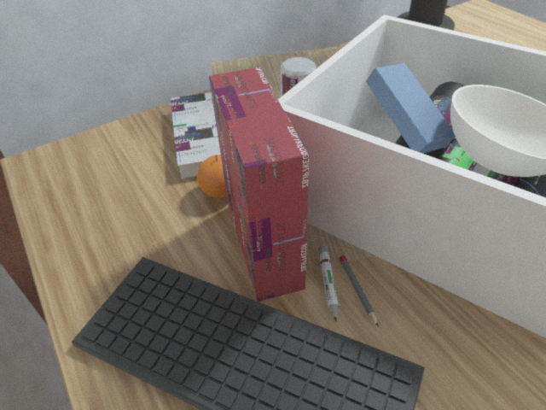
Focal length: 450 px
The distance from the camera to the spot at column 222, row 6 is 98.1 centimetres.
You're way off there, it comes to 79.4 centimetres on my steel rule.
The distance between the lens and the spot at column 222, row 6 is 79.4 centimetres.
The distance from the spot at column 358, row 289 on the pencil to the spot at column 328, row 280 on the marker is 3 centimetres.
